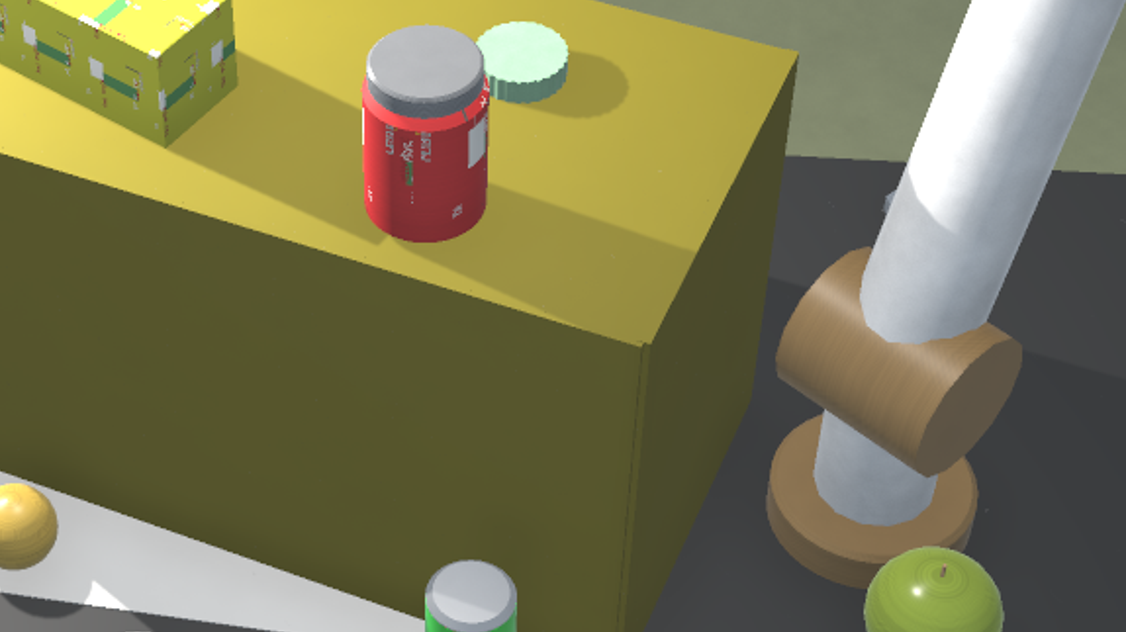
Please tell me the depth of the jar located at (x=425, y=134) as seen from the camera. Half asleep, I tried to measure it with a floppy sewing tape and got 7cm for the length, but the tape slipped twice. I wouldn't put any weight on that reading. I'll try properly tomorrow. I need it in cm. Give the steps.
Real span ~ 11.9 cm
Edges: (425, 26), (425, 241)
Span in the image = 241 - 26 = 215 px
Focal length ~ 2570 px
Depth = focal length * real span / span in the image = 2570 * 11.9 / 215 = 142.2 cm
